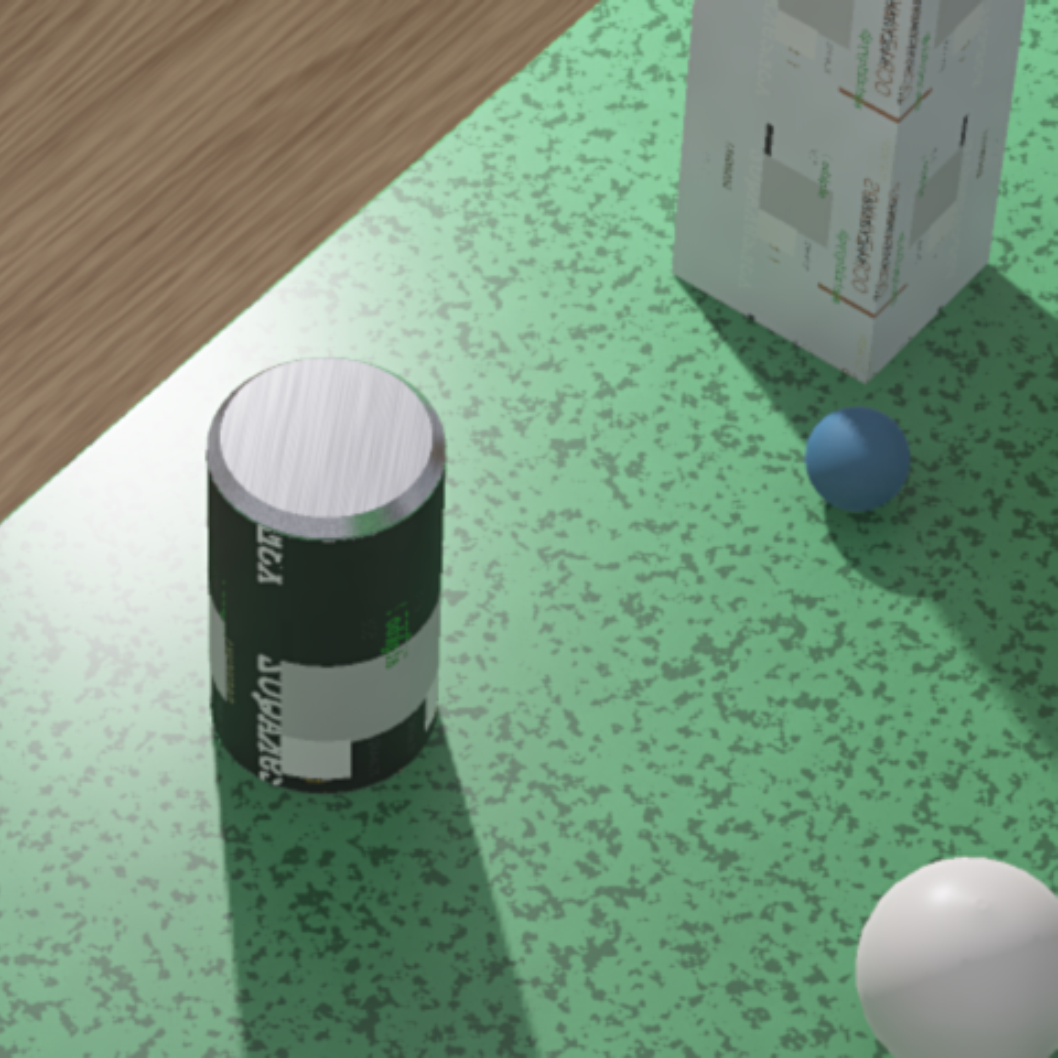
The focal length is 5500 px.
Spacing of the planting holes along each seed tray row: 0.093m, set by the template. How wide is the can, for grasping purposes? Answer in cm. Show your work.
Distance from the camera ≈ 152.6 cm
Opposite edges: (208, 576), (441, 576)
Apparent span = 441 − 208 = 233 px
Actual span = distance from the camera × apparent span / focal length = 152.6 × 233 / 5500 = 6.5 cm
